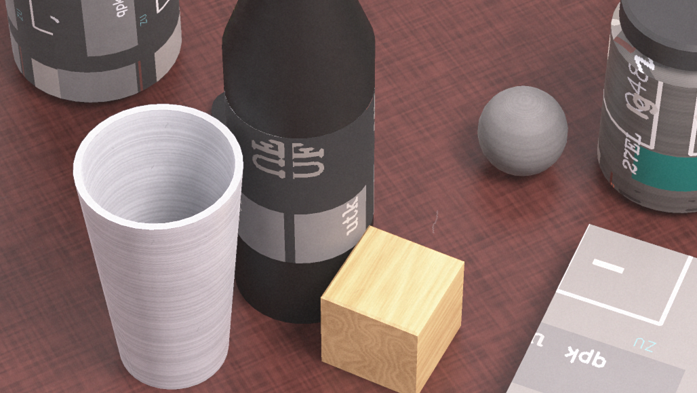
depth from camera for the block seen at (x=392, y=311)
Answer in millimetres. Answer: 988
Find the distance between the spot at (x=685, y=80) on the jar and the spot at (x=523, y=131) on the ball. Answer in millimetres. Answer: 84
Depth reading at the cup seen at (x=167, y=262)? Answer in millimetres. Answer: 944
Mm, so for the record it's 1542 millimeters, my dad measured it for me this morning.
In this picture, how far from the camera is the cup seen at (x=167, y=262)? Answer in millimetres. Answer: 1542
